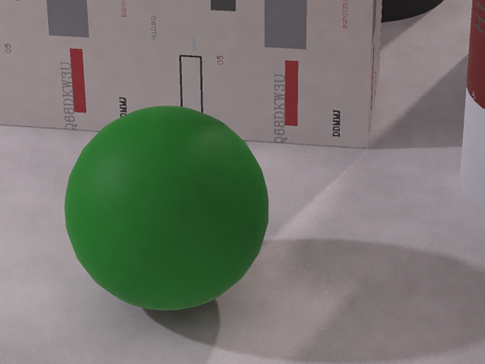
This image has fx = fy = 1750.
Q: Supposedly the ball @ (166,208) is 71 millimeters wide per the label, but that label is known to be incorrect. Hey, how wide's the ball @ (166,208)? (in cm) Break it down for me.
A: Depth ≈ 56.1 cm
Edges: (64, 207), (268, 207)
Size in the image = 268 − 64 = 204 px
Actual size = depth × size in the image ÷ focal length = 56.1 × 204 ÷ 1750 = 6.5 cm
